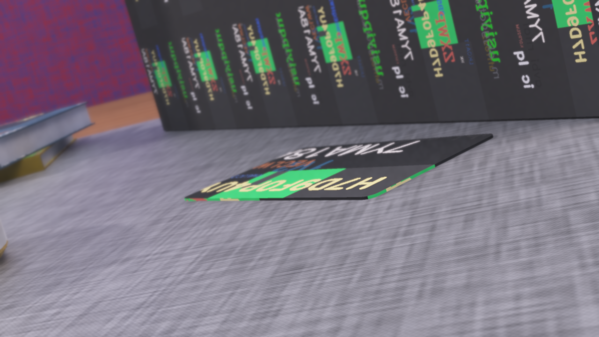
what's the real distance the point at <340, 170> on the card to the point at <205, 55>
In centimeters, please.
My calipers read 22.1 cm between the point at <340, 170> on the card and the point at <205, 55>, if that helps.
22.1

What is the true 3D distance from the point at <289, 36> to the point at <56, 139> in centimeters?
26.8

